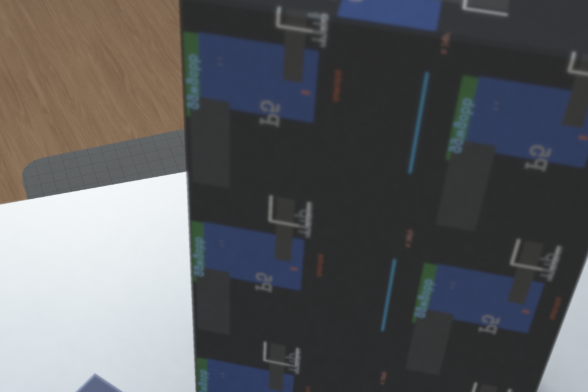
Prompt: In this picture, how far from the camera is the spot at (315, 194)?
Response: 21.5 cm

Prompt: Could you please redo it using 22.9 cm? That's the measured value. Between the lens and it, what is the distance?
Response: 22.9 cm

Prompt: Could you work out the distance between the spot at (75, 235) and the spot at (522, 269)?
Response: 20.2 cm

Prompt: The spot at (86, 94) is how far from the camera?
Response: 218.1 cm

